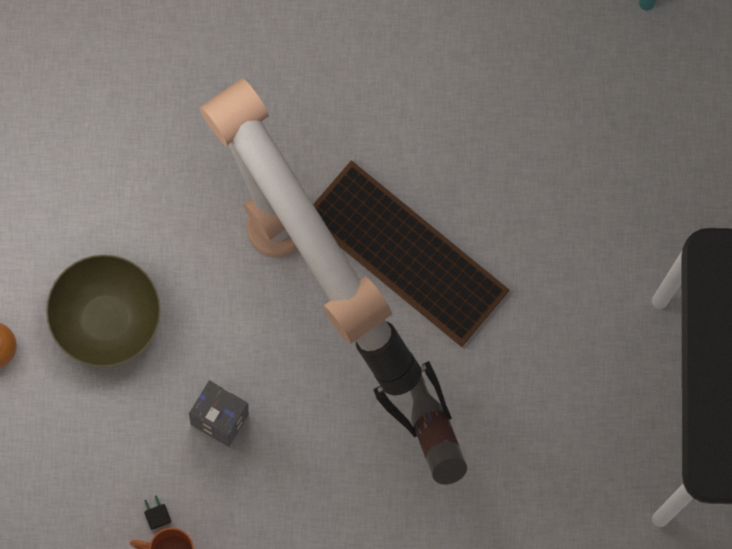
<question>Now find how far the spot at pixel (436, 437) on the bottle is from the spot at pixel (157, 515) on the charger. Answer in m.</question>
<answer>0.51 m</answer>
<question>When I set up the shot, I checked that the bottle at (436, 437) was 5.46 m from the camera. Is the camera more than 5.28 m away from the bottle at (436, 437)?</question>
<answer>Yep</answer>
